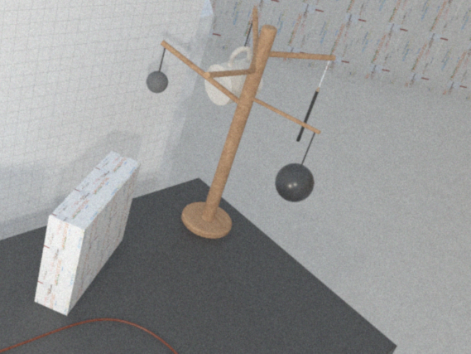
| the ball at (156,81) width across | 1.4 inches |
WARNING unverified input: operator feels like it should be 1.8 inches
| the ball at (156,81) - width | 1.4 inches |
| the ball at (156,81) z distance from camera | 45.7 inches |
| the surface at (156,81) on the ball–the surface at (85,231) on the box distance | 13.5 inches |
